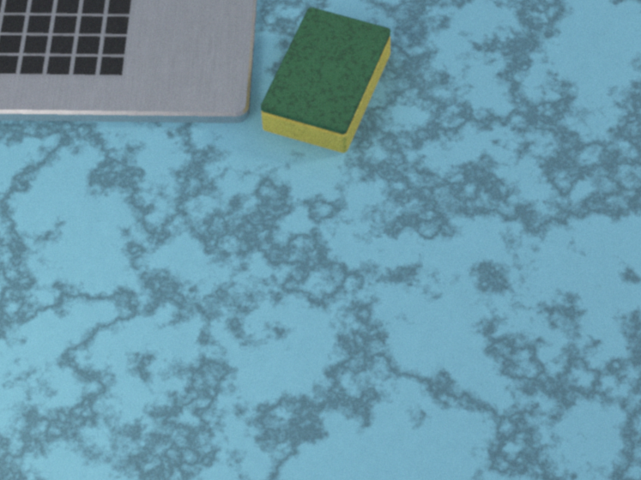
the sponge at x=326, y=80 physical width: 0.07 metres
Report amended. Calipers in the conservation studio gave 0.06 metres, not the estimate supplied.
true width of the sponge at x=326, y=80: 0.06 metres
